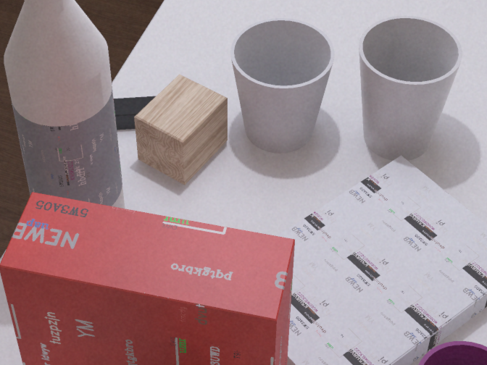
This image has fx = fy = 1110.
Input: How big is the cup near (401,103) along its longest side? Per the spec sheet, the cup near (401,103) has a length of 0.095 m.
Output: 0.095 m end to end.
